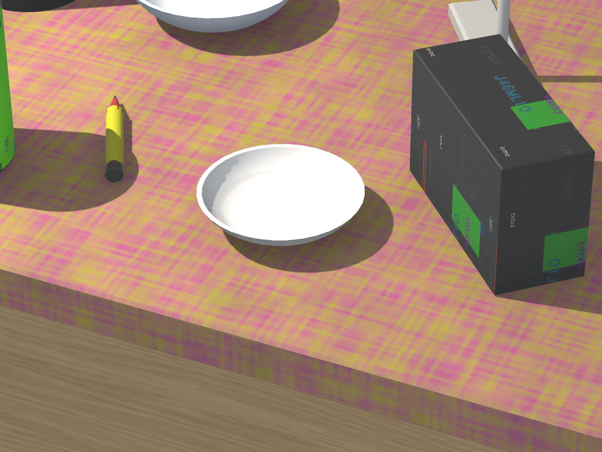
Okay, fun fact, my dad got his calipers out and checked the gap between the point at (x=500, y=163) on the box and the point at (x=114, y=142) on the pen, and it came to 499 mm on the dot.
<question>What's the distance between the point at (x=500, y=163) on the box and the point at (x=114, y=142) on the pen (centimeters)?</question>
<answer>49.9 centimeters.</answer>
